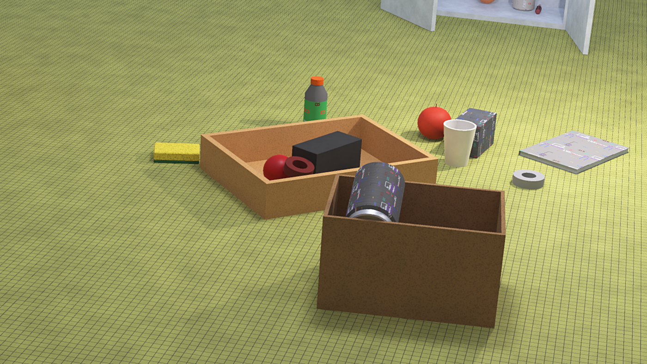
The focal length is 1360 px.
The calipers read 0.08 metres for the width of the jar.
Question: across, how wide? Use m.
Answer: 0.08

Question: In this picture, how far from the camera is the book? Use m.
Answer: 2.86

